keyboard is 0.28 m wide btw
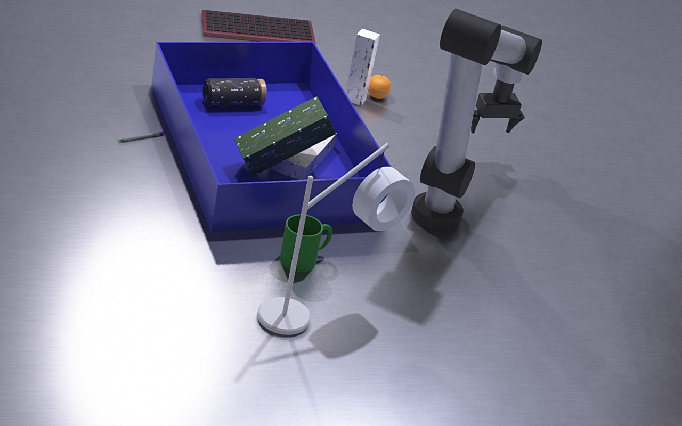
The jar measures 0.07 m across.
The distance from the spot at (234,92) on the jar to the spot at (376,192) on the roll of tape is 0.78 m.
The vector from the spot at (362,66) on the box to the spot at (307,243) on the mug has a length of 0.73 m.
